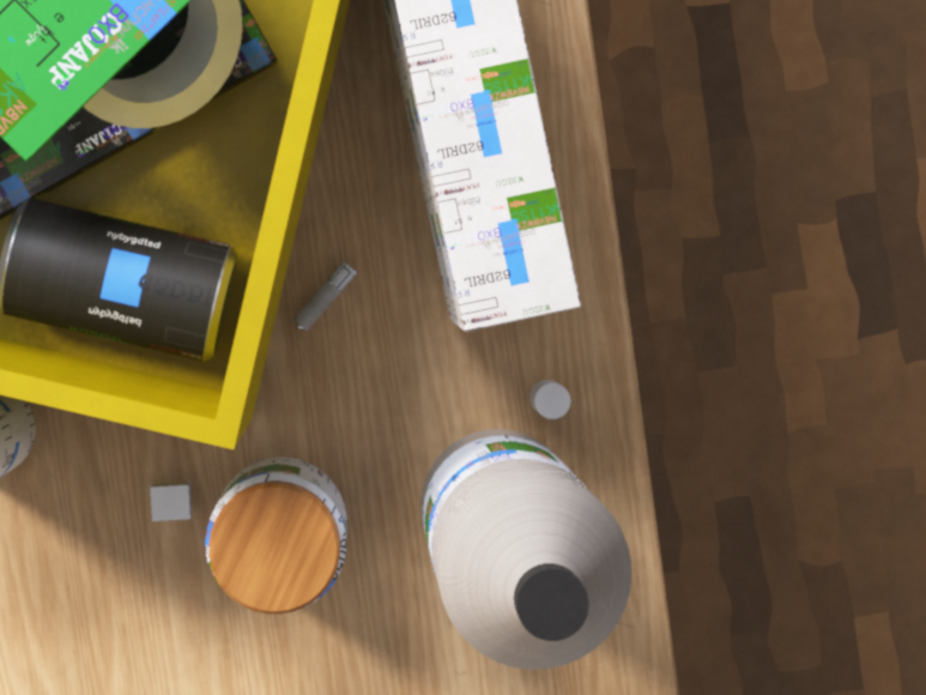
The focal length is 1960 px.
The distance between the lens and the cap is 1090 millimetres.
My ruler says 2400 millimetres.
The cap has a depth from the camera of 2400 millimetres.
